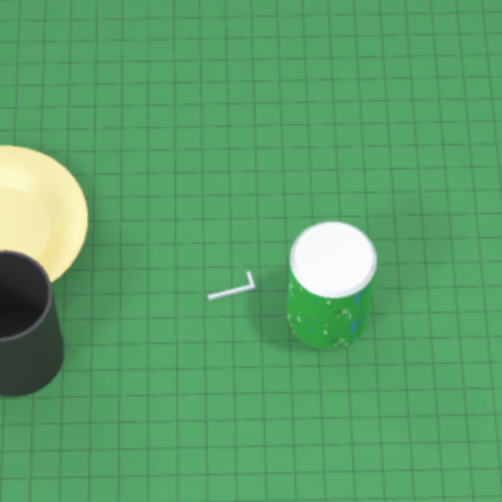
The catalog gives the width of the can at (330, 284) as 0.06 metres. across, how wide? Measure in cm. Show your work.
Actual span = 6.0 cm, as given
No estimate is needed, so the answer is 6.0 cm.
